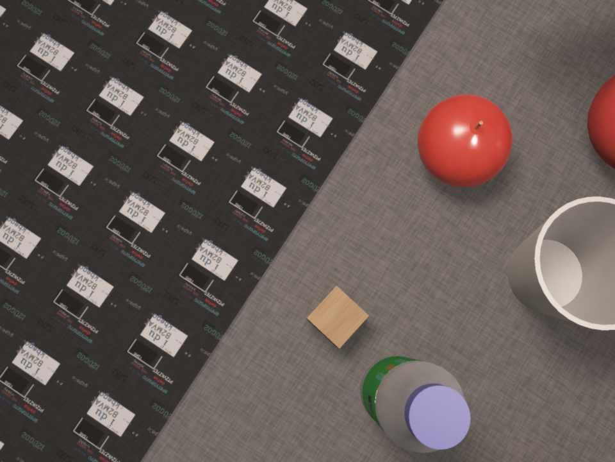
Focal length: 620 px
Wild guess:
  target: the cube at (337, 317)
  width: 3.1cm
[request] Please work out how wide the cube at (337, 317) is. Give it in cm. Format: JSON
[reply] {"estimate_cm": 2.9}
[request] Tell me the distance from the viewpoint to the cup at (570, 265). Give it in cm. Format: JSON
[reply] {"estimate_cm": 44.9}
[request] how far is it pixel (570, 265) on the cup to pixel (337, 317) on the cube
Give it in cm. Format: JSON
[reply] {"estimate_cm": 17.6}
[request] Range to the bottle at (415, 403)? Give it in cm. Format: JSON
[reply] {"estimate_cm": 30.3}
